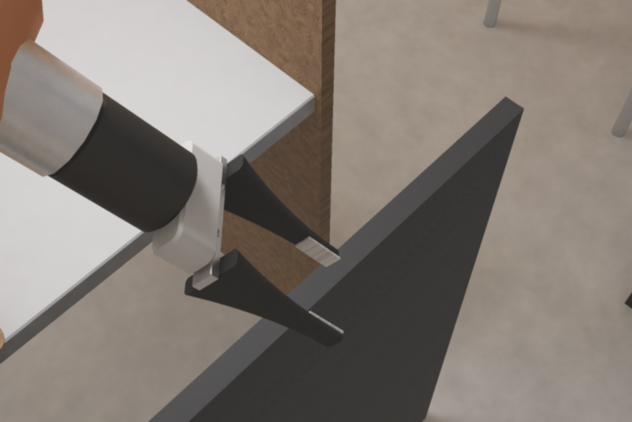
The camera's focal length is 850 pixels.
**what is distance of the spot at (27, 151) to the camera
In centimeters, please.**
40.4 cm

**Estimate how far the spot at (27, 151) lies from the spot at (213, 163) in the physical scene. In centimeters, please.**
11.6 cm

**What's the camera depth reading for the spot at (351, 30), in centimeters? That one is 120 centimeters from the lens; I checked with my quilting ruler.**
120 cm

